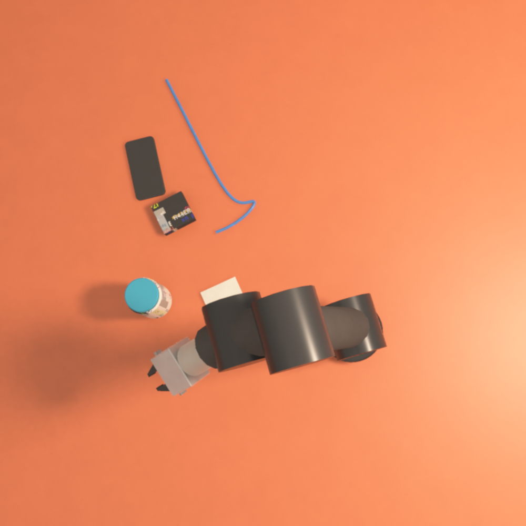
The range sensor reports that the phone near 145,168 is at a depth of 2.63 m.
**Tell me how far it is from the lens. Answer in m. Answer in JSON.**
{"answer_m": 2.63}

